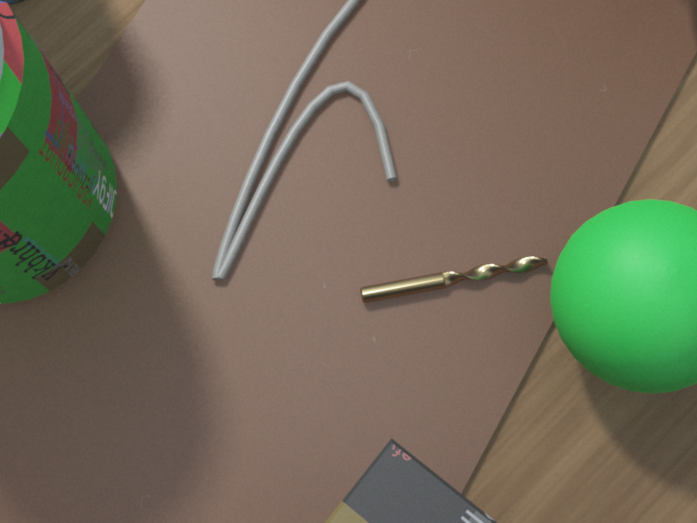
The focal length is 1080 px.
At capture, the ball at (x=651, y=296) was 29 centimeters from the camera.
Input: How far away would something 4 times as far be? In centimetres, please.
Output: It works out to 116 centimeters.
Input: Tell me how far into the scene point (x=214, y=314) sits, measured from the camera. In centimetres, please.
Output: That's 35.2 centimeters.
